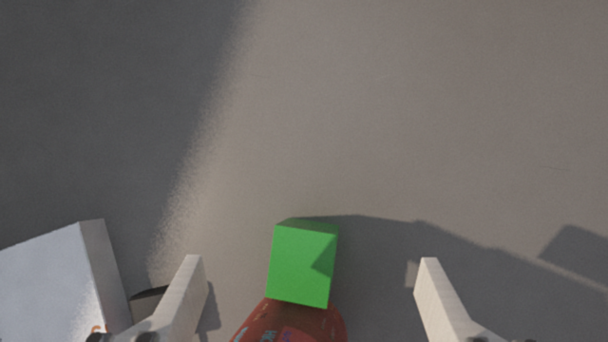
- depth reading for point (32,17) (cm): 26
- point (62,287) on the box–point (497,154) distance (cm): 29
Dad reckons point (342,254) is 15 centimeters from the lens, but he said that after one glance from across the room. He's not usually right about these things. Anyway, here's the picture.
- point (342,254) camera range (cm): 21
